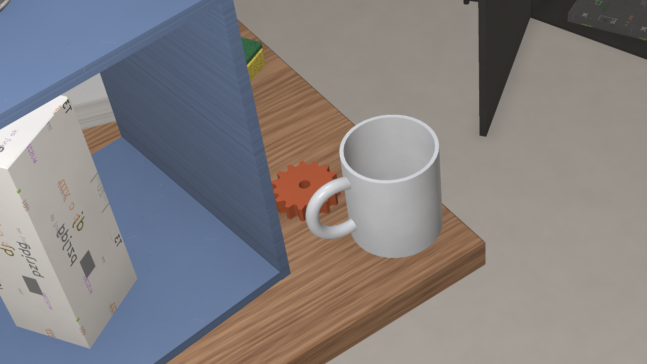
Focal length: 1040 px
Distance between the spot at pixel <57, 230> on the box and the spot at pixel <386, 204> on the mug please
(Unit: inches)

9.1

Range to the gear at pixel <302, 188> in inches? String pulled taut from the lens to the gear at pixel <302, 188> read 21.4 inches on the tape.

21.4

